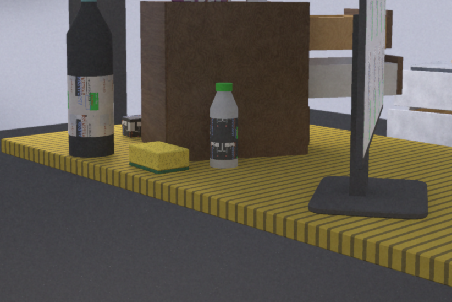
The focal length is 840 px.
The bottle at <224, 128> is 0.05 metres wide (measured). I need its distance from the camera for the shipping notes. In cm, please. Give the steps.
Real size: about 5.0 cm (given)
Edge pixels: (210, 125), (237, 125)
Size in pixels = 237 - 210 = 27 px
Depth = focal length * real size / size in pixels = 840 * 5.0 / 27 = 155.6 cm
